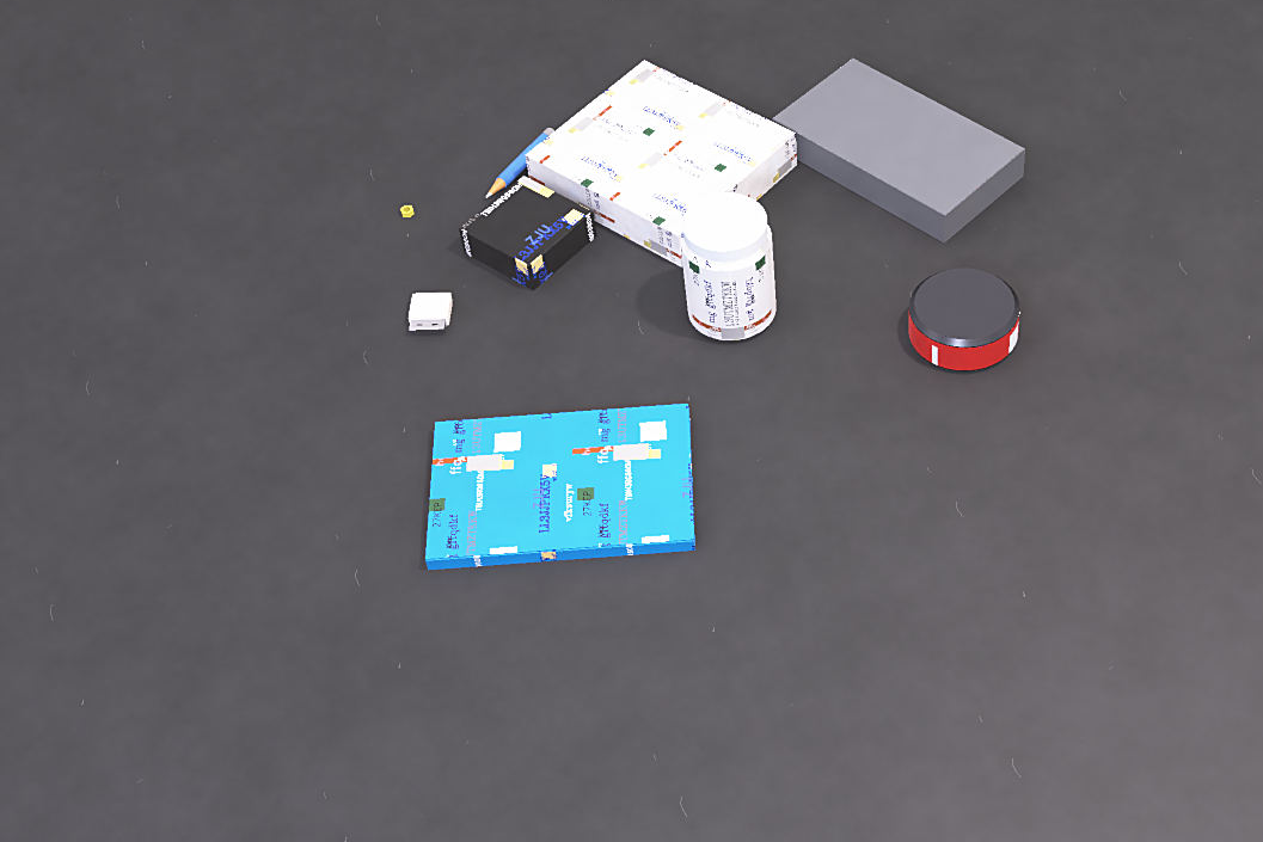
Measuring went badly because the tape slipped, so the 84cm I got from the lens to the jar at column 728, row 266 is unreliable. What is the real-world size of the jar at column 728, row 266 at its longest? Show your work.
Depth: about 153.7 cm
Edge pixels: (723, 194), (732, 339)
Span in the image = sqrt((732 - 723)^2 + (339 - 194)^2) = 145 px
Focal length: about 2000 px
True span = depth * span in the image / focal length = 153.7 * 145 / 2000 = 11.1 cm
